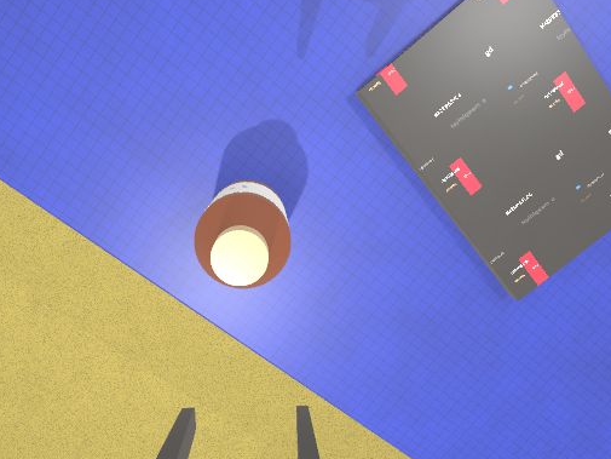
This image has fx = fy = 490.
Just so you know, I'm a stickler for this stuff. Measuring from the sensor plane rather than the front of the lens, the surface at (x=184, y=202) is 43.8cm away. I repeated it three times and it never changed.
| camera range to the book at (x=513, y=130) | 43.1cm |
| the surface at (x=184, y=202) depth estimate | 43.8cm |
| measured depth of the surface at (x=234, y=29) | 41.3cm |
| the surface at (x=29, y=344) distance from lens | 120cm |
